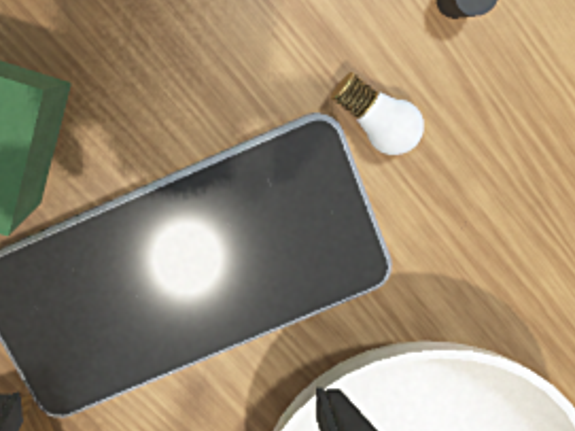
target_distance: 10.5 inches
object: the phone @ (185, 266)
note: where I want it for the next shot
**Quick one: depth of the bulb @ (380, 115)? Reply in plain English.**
It's about 8.9 inches away.

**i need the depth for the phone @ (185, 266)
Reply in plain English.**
9.4 inches, roughly.

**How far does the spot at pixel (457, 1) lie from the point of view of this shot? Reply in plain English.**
8.7 inches, roughly.

